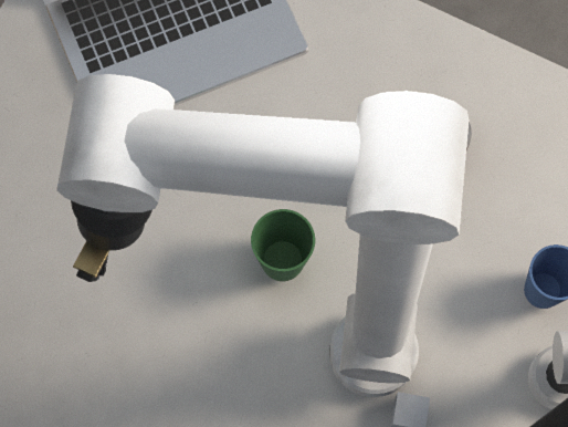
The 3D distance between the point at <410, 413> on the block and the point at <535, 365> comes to 6.5in.
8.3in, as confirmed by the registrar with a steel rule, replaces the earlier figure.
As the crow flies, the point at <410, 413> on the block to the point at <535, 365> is 8.3in.
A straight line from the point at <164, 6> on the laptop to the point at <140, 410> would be 27.1in long.
